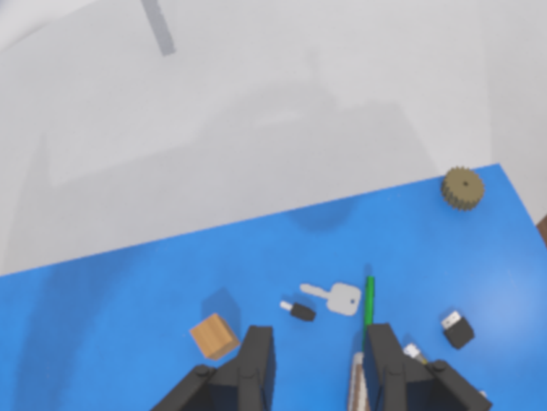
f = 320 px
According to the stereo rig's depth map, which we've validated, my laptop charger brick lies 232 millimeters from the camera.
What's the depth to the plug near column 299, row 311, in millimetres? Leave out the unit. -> 255
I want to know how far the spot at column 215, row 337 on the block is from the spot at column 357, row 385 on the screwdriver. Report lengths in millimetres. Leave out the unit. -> 117
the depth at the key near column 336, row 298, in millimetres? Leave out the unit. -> 265
